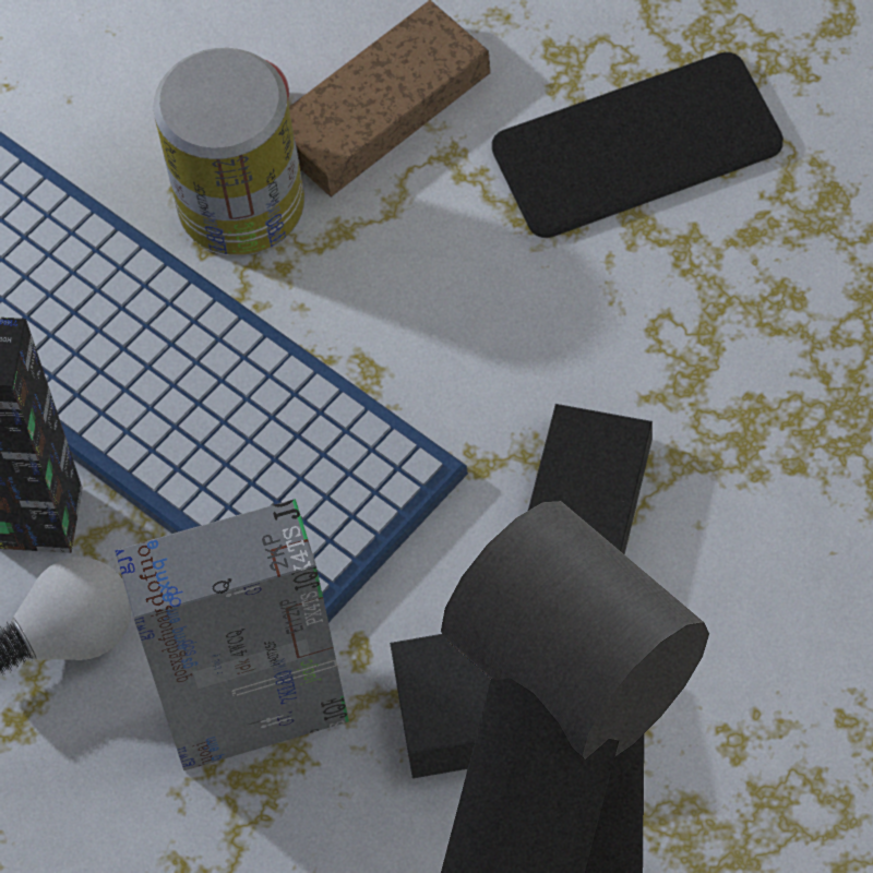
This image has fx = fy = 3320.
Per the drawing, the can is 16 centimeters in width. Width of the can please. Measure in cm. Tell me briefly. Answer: From what you told me, 16 centimeters.
